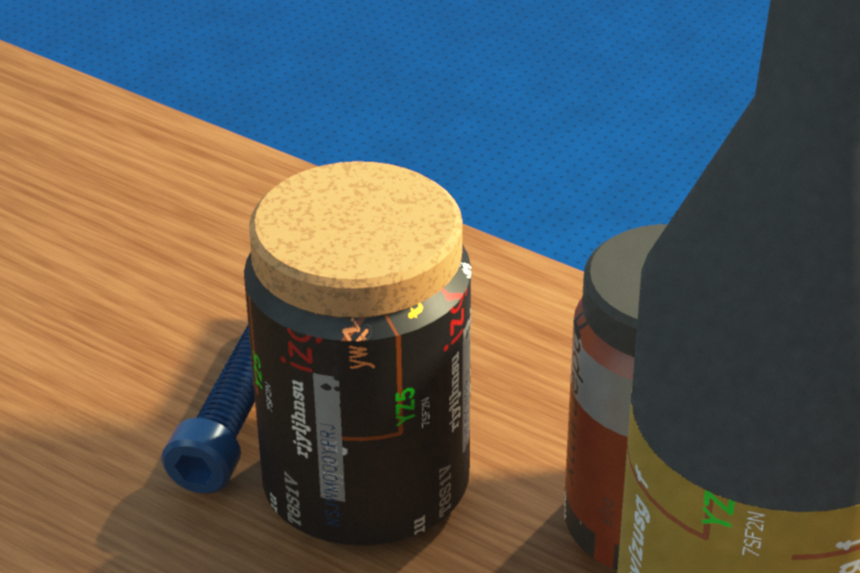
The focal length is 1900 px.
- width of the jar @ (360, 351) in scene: 7 cm.
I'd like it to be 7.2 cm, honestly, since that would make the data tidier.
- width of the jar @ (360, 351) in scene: 7 cm.
